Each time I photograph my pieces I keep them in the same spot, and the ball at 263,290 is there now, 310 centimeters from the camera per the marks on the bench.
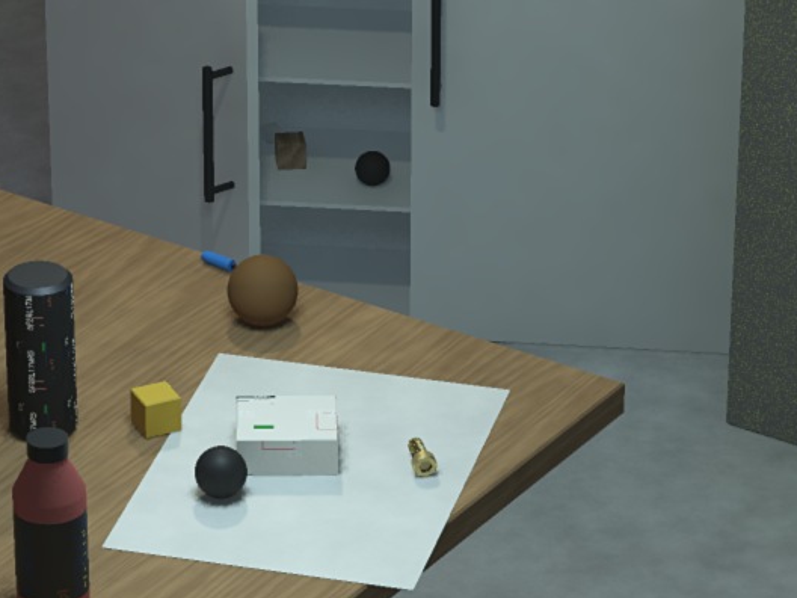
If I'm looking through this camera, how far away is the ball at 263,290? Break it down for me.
Distance = 310.0 cm, as given
There's nothing to calculate: the depth is 310.0 cm.
